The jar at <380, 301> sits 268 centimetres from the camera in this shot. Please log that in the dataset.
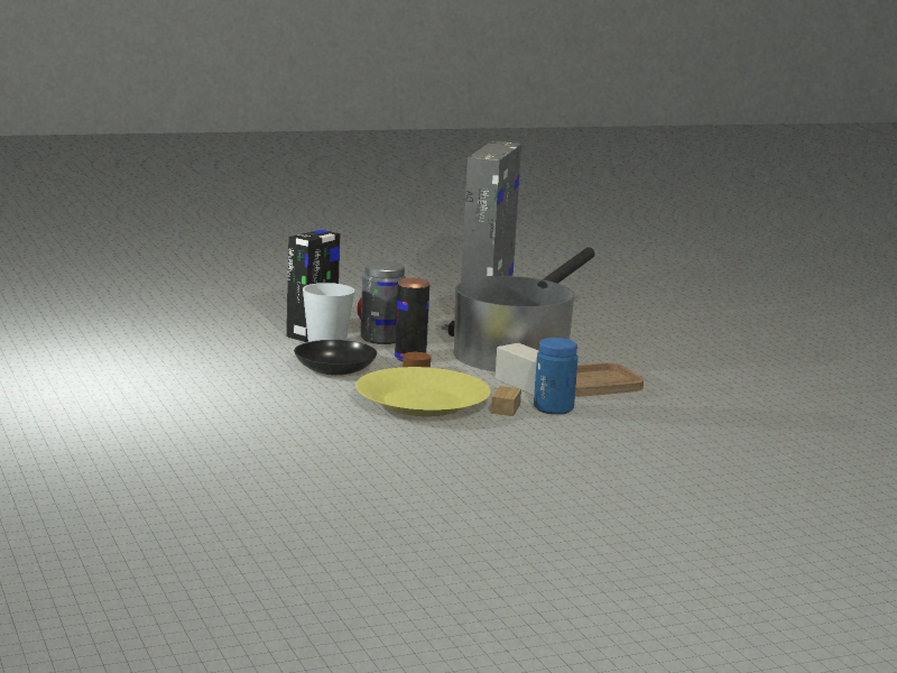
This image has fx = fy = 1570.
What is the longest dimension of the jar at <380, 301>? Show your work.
Distance = 268.0 cm (given)
Edges: (380, 344), (384, 262)
Size in pixels = √((384 − 380)² + (344 − 262)²) = 82 px
Actual size = distance × size in pixels / focal length = 268.0 × 82 / 1570 = 14.0 cm
